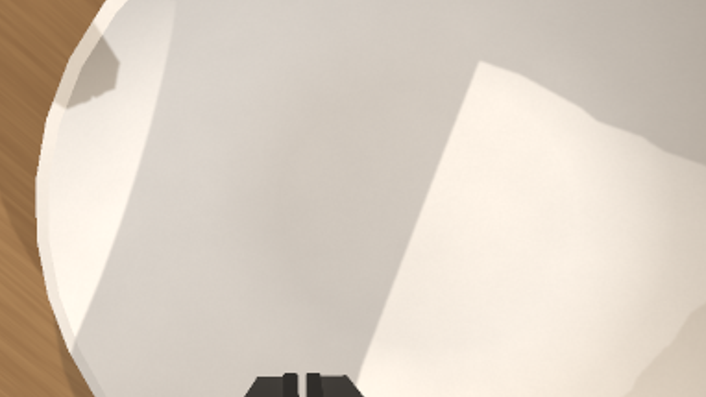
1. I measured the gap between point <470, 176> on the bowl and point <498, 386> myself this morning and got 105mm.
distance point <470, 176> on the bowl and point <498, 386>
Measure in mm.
105
